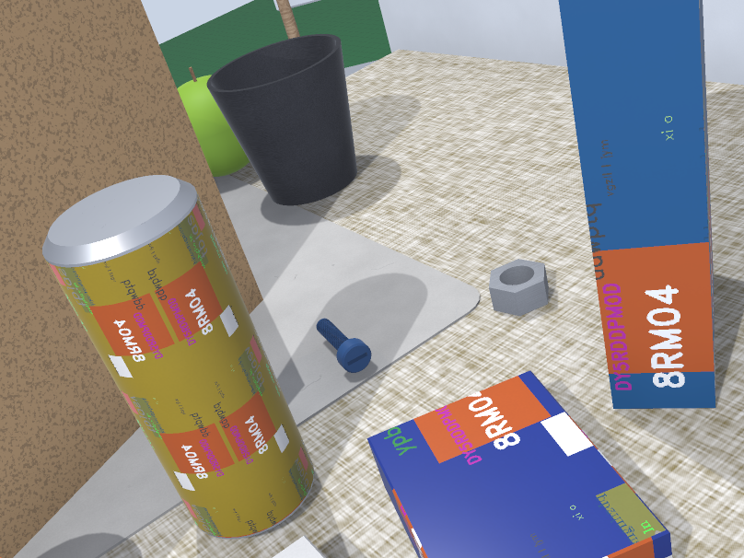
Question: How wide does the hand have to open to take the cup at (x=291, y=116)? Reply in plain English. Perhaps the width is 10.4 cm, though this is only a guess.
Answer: Looks like 7.3 cm.

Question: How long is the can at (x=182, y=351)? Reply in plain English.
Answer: close to 13.8 cm

